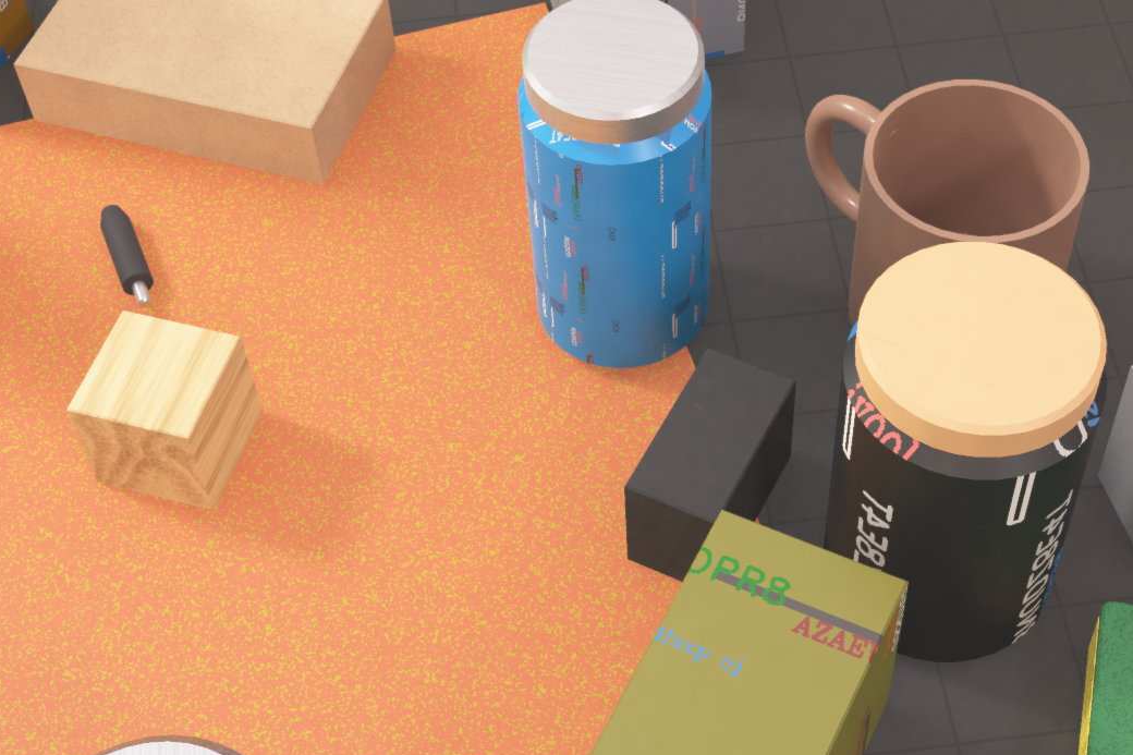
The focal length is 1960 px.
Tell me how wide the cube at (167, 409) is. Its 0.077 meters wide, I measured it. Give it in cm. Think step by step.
True span = 7.7 cm (as stated)
No estimate is needed, so the answer is 7.7 cm.
